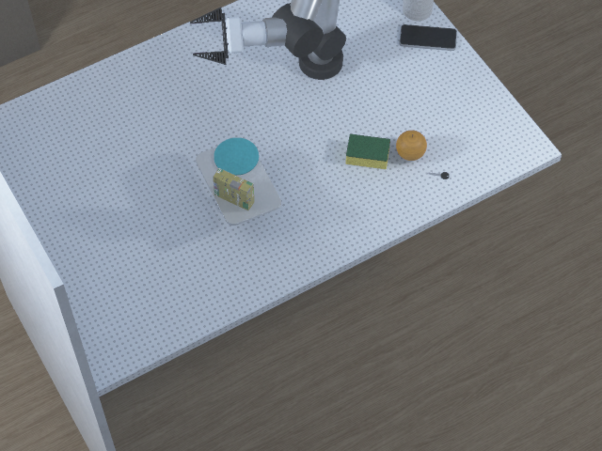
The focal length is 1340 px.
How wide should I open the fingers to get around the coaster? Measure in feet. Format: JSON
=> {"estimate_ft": 0.3}
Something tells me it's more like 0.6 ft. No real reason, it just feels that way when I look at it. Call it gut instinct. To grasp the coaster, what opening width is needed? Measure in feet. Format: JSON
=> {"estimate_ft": 0.3}
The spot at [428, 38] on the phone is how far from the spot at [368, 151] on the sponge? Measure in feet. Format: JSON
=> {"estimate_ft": 1.3}
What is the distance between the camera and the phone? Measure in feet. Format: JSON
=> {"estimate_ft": 11.1}
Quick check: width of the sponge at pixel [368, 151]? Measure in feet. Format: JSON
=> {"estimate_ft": 0.3}
